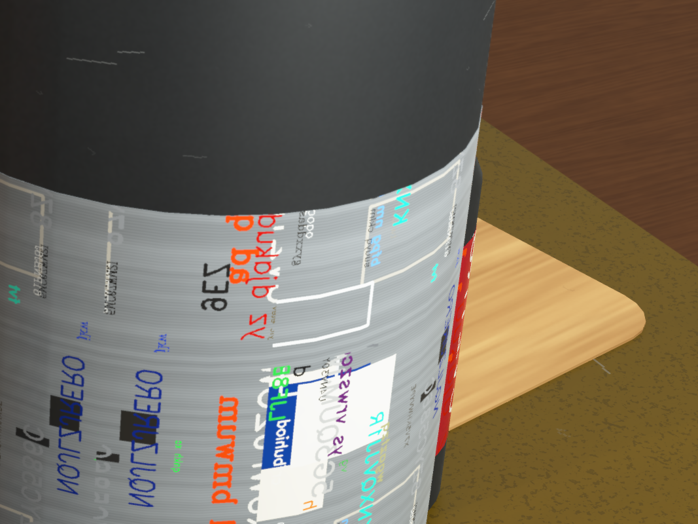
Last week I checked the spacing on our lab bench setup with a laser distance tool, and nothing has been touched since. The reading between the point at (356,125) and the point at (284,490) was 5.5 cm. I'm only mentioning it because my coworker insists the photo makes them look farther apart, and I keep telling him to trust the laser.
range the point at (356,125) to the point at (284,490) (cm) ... 5.5
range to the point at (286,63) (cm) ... 29
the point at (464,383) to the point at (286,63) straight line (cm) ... 26
